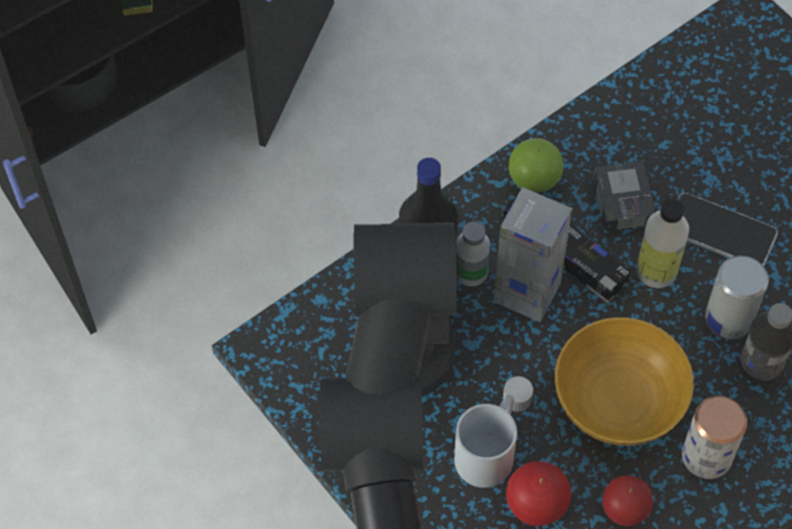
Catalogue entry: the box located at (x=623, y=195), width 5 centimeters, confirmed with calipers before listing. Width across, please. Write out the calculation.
Real span ≈ 5.0 cm, as given
Answer: 5.0 cm
